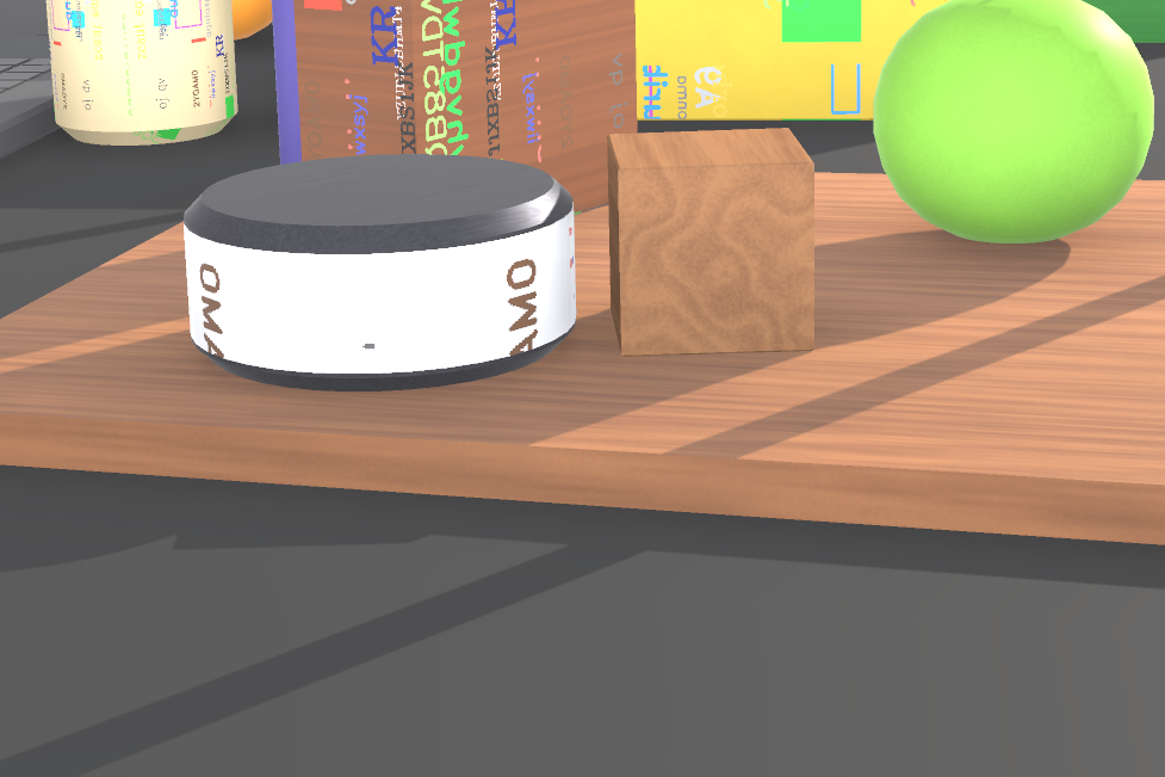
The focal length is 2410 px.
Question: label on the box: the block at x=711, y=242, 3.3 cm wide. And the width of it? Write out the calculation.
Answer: Physical size ≈ 3.3 cm (given)
There's nothing to calculate: the width is 3.3 cm.
